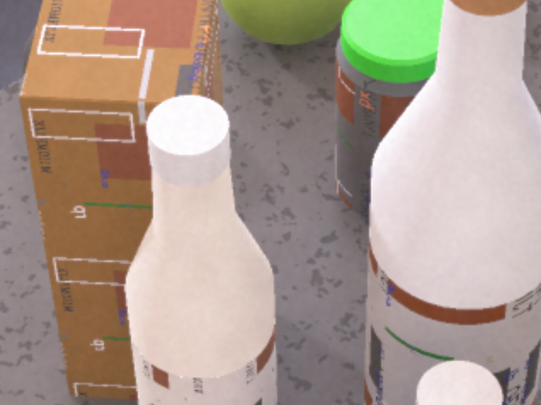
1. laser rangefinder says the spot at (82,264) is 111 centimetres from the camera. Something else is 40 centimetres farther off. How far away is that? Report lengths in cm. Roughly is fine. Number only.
151
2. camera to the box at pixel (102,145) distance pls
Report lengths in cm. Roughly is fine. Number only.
103
